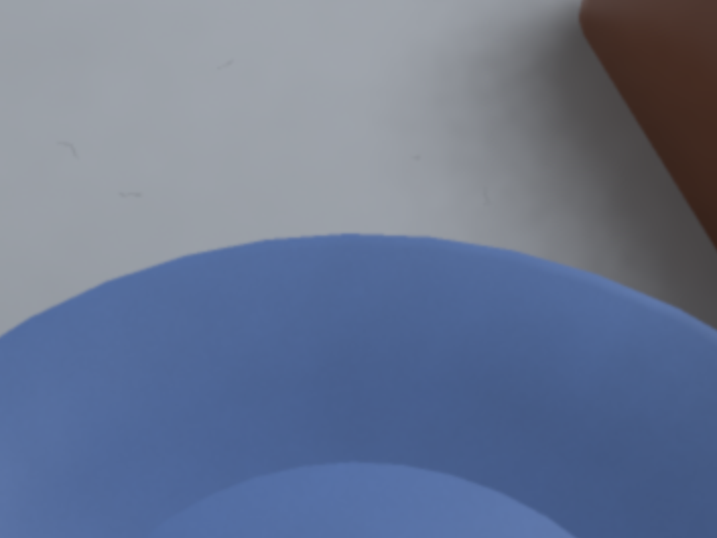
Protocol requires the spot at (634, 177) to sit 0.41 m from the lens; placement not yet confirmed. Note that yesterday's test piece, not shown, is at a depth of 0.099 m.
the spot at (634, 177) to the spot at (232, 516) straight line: 0.114 m
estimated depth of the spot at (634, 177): 0.242 m
